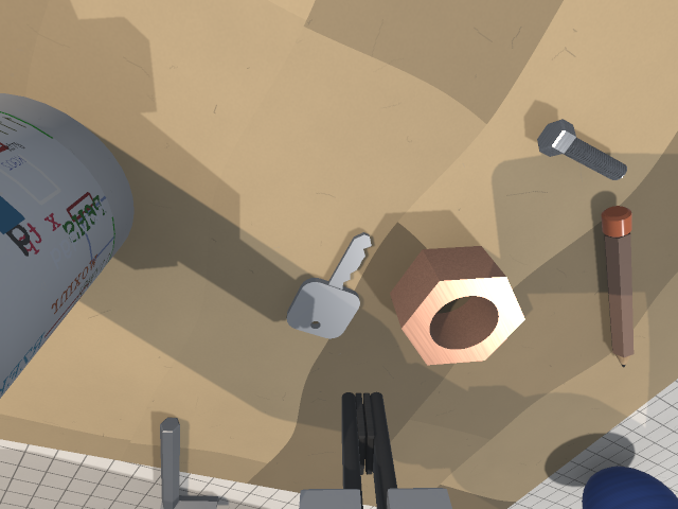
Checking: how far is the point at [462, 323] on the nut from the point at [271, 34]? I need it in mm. 118 mm
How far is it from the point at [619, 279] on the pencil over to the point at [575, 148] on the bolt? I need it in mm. 61 mm
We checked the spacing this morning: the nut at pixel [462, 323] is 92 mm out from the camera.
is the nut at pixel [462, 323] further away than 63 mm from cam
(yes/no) yes
